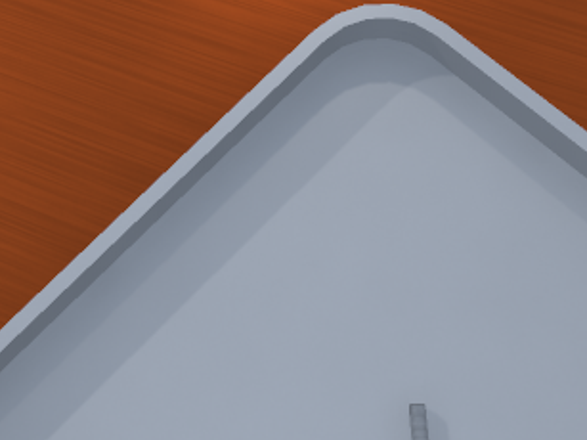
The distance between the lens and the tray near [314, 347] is 16.6 cm.
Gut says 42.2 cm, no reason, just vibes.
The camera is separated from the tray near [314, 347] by 16.6 cm.
